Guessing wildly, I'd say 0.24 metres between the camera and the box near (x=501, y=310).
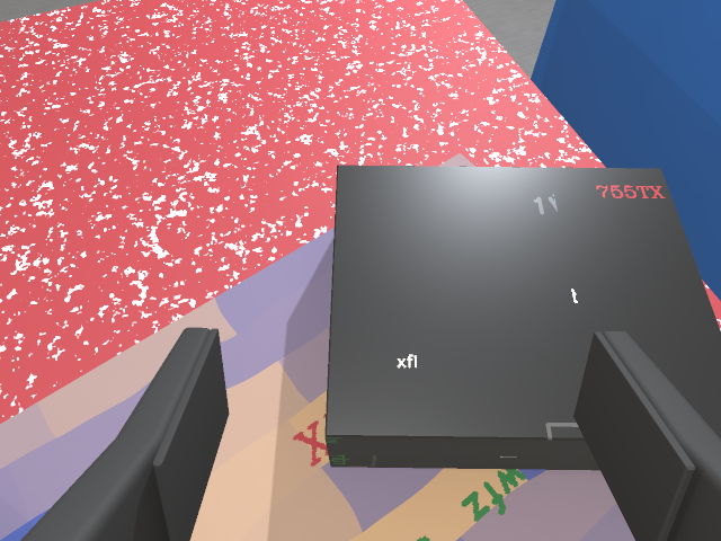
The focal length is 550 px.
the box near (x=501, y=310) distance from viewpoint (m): 0.27
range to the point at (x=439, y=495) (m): 0.28
